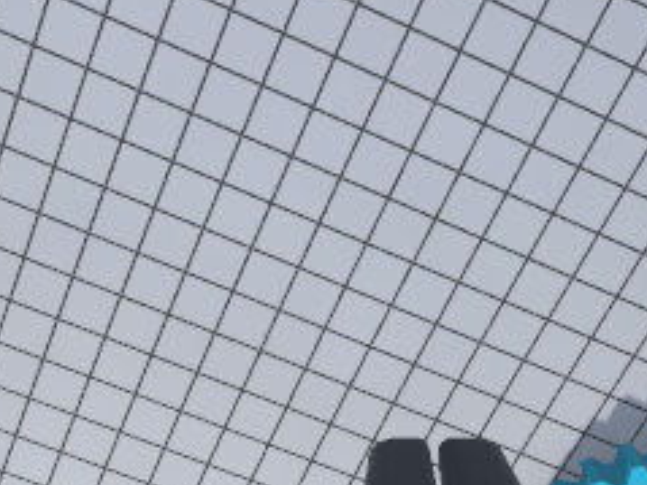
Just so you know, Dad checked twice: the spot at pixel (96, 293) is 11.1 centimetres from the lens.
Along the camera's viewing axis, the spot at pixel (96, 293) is 11.1 centimetres out.
